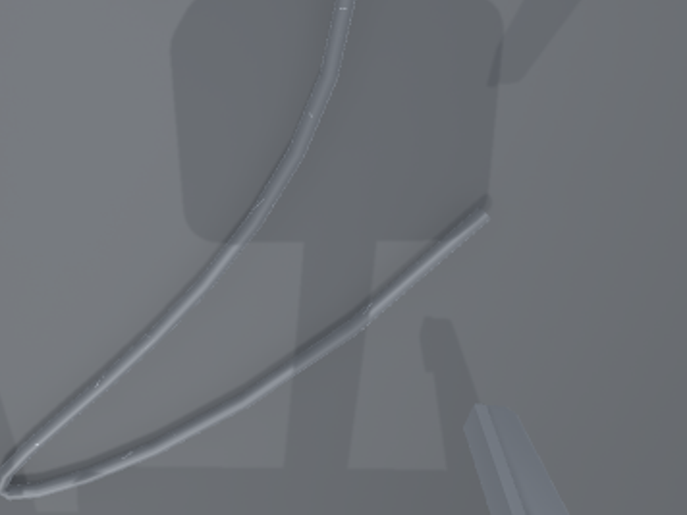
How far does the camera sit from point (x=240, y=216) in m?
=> 0.128 meters
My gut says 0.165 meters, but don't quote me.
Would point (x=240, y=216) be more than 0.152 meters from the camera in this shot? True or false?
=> false
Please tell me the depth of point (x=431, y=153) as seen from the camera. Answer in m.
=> 0.132 meters
